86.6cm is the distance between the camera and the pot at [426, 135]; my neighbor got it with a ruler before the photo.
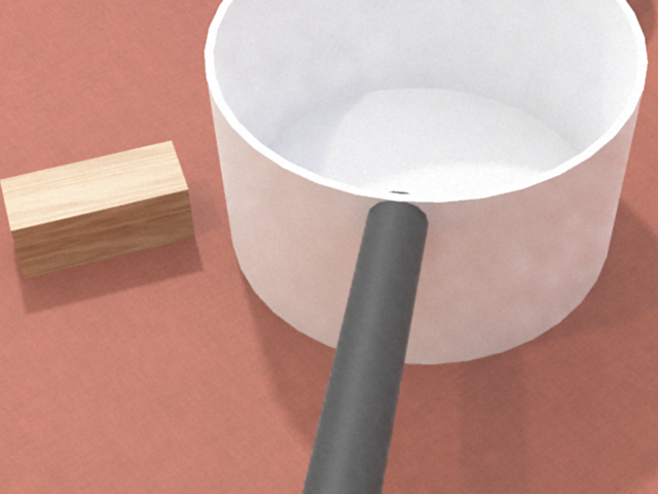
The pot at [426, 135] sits 86.6cm from the camera.
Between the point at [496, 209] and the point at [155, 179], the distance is 22.3cm.
